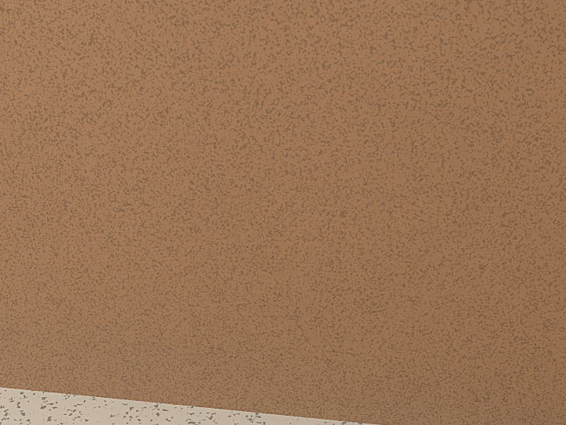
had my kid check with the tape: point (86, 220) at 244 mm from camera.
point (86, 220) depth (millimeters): 244
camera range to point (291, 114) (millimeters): 215
